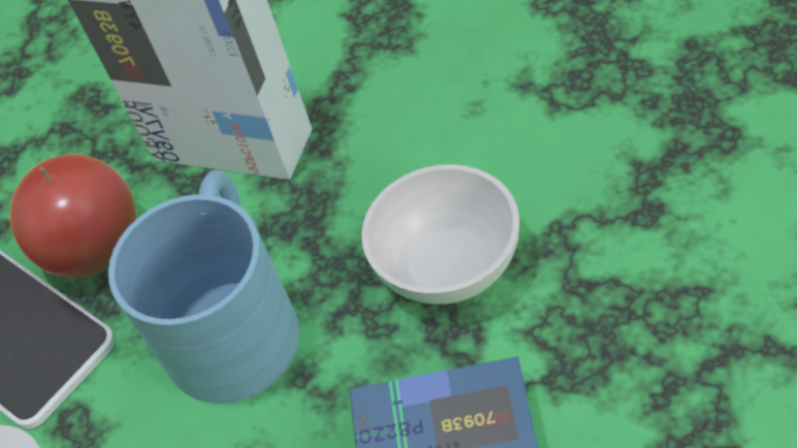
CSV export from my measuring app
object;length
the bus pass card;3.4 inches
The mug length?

4.4 inches.

